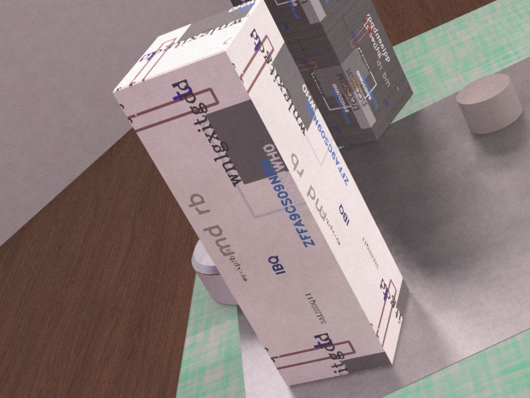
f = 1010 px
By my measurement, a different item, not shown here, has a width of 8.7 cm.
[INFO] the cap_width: 4 cm.
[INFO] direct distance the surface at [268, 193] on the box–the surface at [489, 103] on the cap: 26.6 cm.
